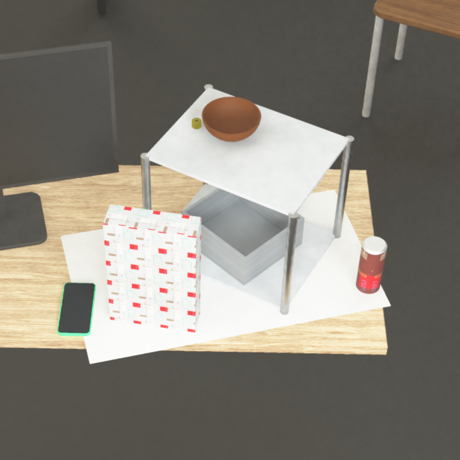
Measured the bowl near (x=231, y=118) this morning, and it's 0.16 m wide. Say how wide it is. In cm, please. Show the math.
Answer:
Physical span = 16.0 cm, as given
Answer: 16.0 cm
